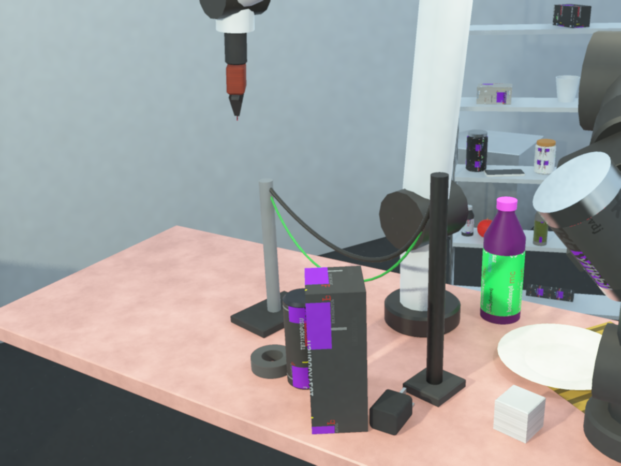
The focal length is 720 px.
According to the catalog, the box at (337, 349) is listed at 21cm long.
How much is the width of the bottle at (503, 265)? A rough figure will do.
6cm
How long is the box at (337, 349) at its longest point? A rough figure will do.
21cm
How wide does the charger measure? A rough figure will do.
6cm
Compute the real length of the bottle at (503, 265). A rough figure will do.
20cm
